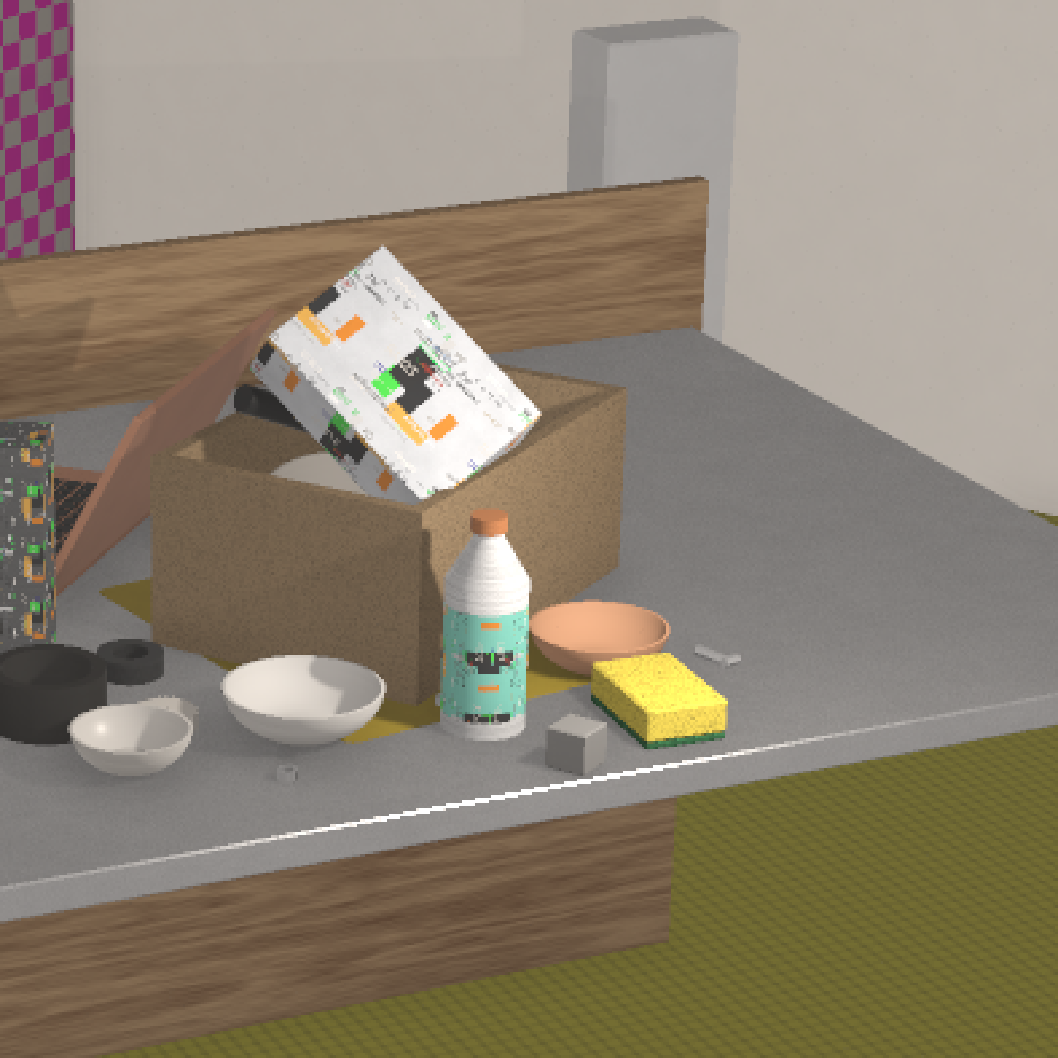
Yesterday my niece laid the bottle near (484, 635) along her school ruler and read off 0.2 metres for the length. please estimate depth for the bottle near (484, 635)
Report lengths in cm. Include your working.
True size ≈ 20.0 cm (from the question)
Endpoints: (482, 740), (489, 509)
Size in the image = √((489 - 482)² + (740 - 509)²) = 231 px
Focal length ≈ 3850 px
Depth = focal length · true size / size in the image = 3850 · 20.0 / 231 = 333.3 cm
